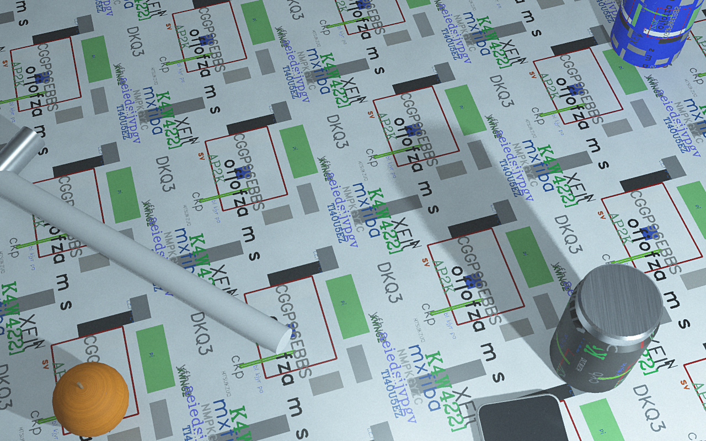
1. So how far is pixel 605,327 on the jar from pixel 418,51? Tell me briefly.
Estimated: 39.4 cm.
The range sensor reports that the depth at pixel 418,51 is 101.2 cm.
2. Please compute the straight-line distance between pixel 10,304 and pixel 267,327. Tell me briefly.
Straight line: 25 cm.
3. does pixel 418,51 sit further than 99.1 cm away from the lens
yes
